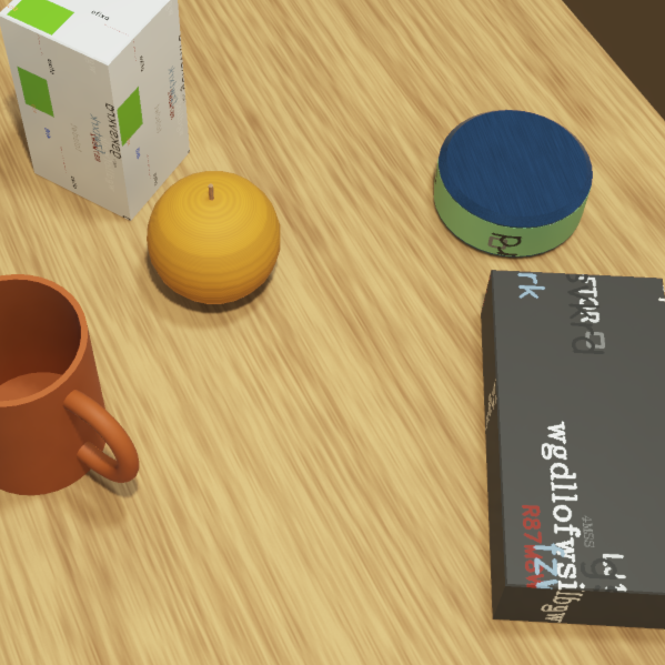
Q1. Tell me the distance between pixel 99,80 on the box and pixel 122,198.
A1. 9.1 cm

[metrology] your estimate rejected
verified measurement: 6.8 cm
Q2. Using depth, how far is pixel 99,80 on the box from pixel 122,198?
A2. 6.8 cm

